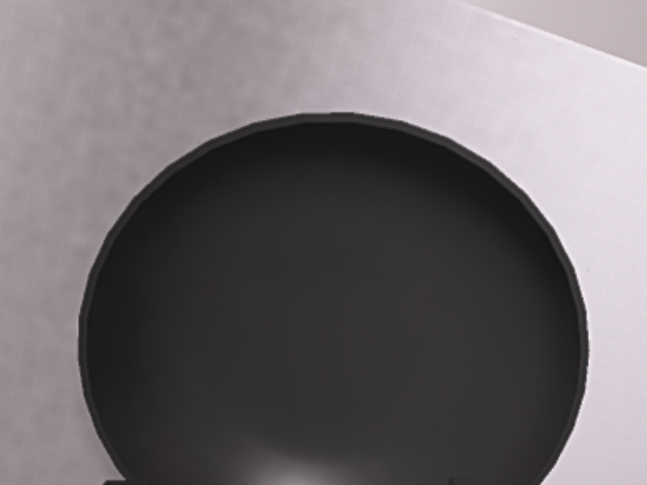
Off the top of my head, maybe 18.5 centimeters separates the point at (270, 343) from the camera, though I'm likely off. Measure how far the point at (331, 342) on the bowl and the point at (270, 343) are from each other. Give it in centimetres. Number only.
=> 2.6
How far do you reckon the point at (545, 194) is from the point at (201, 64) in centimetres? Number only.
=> 14.4
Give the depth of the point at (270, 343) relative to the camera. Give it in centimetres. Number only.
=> 25.2
